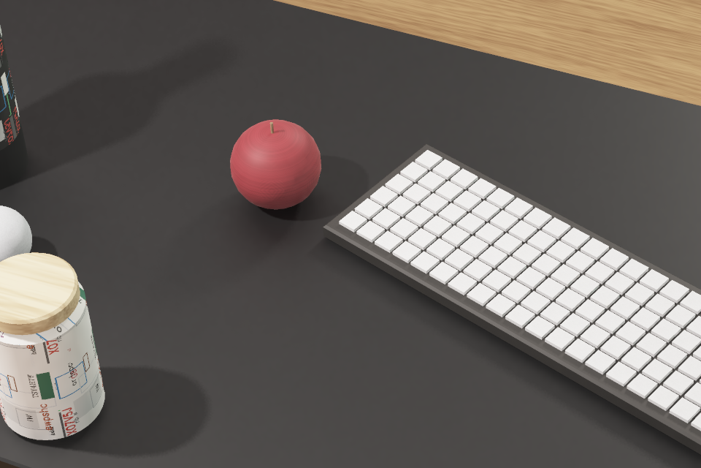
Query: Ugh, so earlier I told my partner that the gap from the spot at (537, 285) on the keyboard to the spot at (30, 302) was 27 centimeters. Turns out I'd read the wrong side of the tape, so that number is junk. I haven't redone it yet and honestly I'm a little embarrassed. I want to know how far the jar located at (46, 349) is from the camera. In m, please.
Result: about 1.46 metres
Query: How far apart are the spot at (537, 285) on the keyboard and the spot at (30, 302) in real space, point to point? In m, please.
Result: about 0.4 metres
